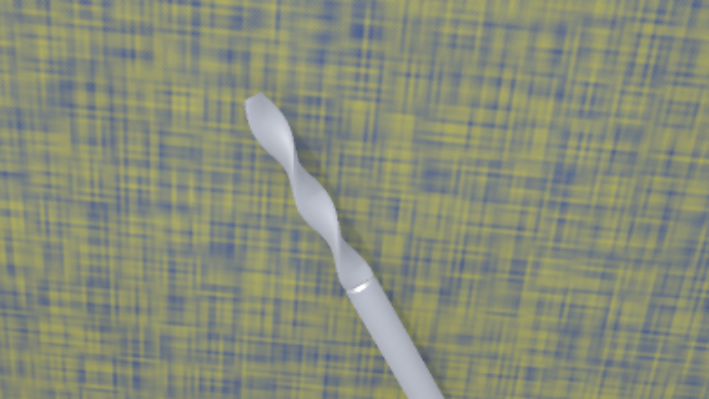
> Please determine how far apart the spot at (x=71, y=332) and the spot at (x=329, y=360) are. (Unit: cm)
I get 8.9 cm.
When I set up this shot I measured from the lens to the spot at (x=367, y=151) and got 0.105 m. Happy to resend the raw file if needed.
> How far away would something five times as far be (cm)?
Going by the figure you gave, it's 52.5 cm.
